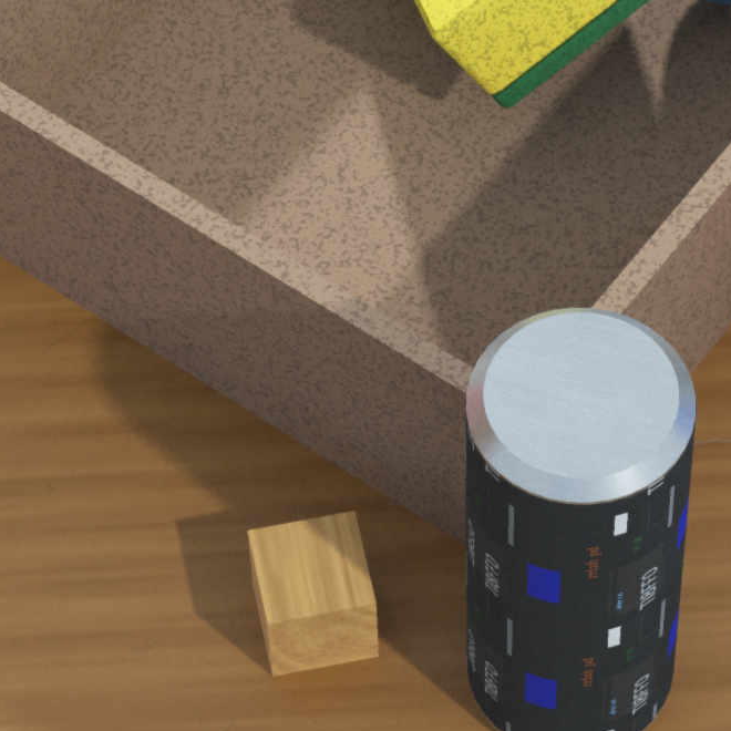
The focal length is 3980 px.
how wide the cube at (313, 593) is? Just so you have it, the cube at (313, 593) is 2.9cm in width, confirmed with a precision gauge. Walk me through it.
Real size = 2.9 cm (your figure)
So the width is 2.9 cm.
